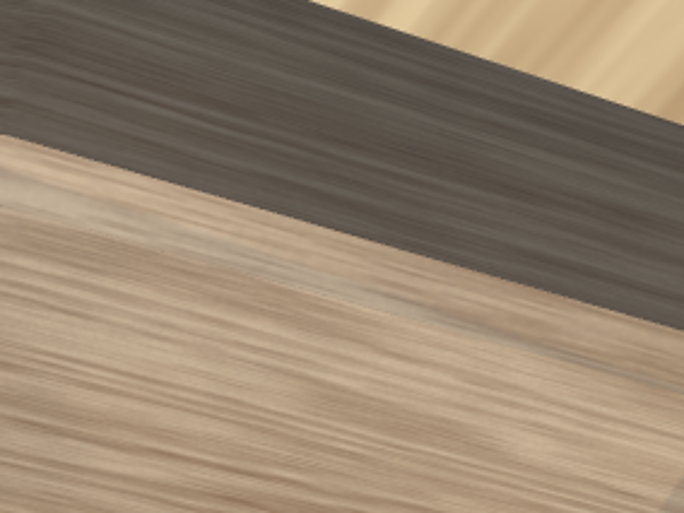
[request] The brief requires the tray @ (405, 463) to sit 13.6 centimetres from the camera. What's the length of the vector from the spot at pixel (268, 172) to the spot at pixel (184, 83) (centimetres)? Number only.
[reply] 1.4
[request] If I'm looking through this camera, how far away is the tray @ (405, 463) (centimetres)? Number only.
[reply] 18.7
